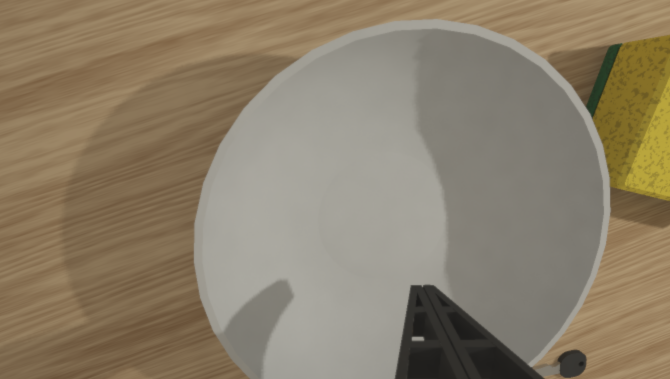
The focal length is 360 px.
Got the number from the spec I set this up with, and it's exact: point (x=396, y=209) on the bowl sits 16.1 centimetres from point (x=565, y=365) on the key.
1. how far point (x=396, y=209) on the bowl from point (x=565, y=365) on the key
16.1 centimetres.
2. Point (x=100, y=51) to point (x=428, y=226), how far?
17.4 centimetres.
